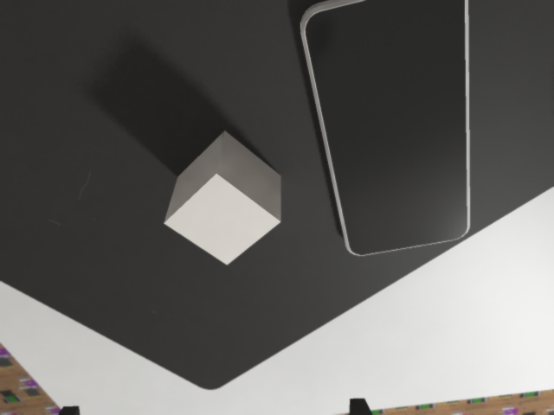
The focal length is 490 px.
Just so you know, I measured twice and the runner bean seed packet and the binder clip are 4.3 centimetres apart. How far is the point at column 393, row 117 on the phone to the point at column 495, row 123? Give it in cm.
5.7
